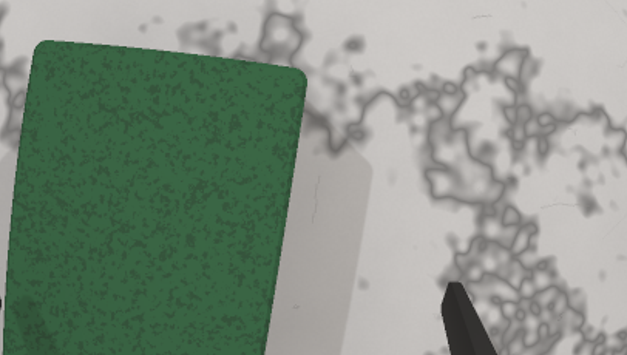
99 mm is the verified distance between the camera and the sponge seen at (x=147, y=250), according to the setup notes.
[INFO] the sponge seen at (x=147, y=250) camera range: 99 mm
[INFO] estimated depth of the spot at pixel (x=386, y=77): 129 mm
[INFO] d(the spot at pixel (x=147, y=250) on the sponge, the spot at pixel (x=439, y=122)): 72 mm
